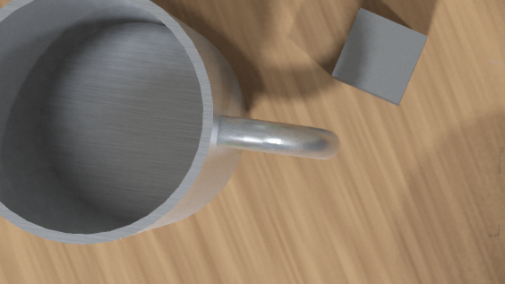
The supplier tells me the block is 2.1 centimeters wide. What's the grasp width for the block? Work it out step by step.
True size ≈ 2.1 cm (as stated)
So the width is 2.1 cm.
